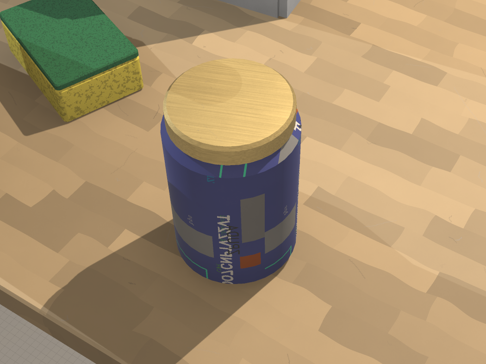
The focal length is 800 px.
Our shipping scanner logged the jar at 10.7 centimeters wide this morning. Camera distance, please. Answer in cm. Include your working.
Real size = 10.7 cm (given)
Edges: (166, 171), (299, 171)
Apparent size = 299 - 166 = 133 px
Distance from the camera = focal length × real size / apparent size = 800 × 10.7 / 133 = 64.4 cm
